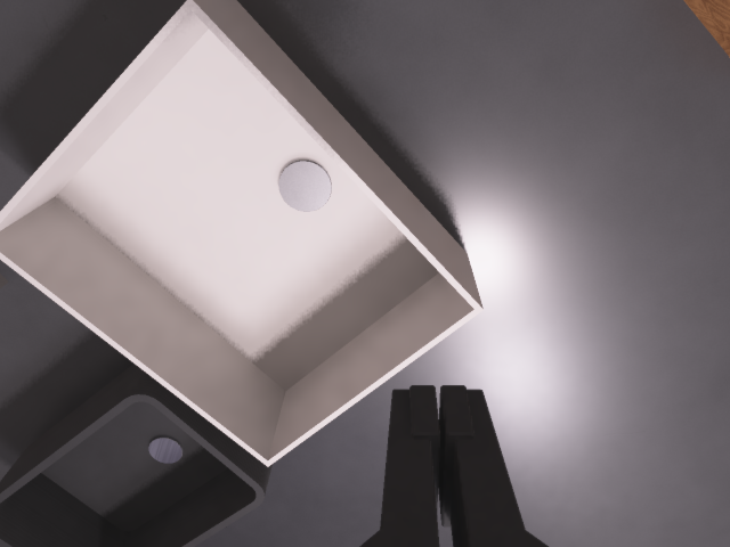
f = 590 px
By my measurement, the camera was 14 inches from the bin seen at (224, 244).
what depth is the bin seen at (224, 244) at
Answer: 14 inches
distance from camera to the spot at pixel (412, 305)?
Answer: 13.8 inches
